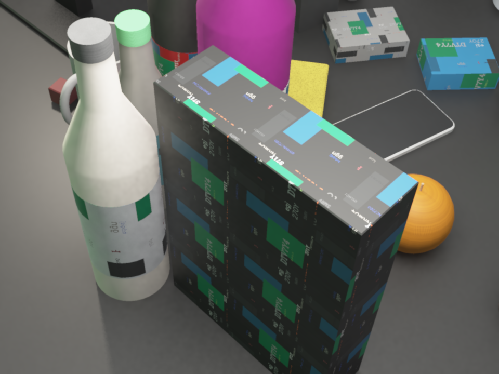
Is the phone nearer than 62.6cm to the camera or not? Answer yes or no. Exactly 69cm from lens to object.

No.

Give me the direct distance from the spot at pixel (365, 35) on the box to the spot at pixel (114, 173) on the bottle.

I get 39cm.

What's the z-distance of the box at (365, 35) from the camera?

That's 75cm.

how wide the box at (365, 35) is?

8.2cm wide.

